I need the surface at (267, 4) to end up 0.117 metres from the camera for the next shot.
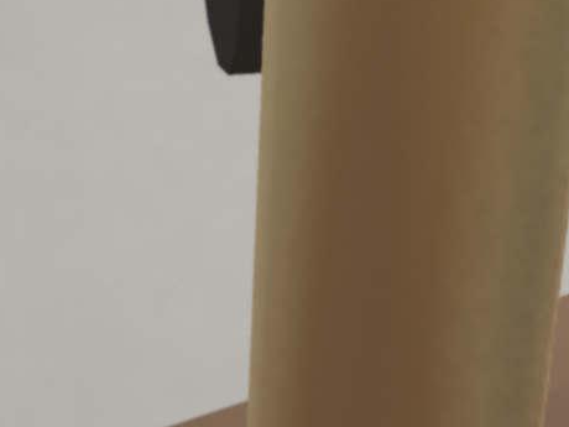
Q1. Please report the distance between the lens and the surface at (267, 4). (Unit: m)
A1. 0.625 metres.

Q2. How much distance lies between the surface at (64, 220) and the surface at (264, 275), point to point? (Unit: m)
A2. 1.58 metres.

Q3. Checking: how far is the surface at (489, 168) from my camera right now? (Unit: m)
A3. 0.616 metres.

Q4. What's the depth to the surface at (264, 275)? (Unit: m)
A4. 0.662 metres.

